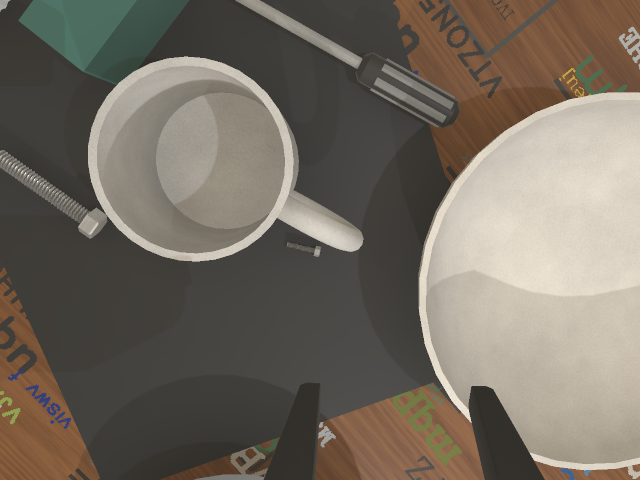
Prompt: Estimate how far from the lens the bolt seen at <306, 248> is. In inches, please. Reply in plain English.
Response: Along the camera's viewing axis, the bolt seen at <306, 248> is 10.9 in out.

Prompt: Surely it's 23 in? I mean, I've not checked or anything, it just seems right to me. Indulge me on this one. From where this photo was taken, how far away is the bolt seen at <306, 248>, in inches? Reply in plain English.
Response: The bolt seen at <306, 248> has a depth from the camera of 10.9 in.

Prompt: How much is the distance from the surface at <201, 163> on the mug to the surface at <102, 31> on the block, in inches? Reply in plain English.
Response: Measured in 3D, the distance from the surface at <201, 163> on the mug to the surface at <102, 31> on the block is 2.8 in.

